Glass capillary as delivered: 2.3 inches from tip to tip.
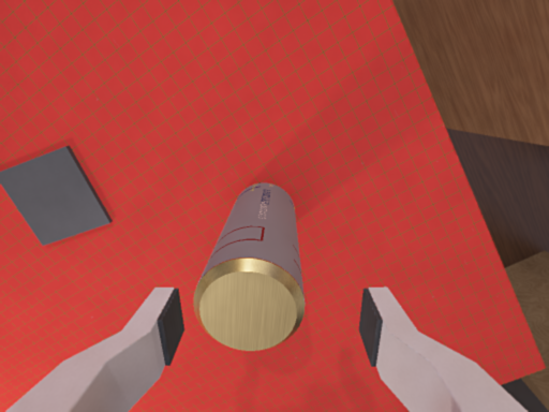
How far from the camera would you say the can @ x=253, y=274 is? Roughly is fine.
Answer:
About 5 inches from the camera.
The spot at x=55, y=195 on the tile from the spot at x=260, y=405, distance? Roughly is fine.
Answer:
12 inches
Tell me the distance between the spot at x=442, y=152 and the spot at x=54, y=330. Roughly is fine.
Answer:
About 17 inches apart.
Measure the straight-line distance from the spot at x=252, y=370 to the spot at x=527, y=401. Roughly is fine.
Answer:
That's roughly 18 inches.
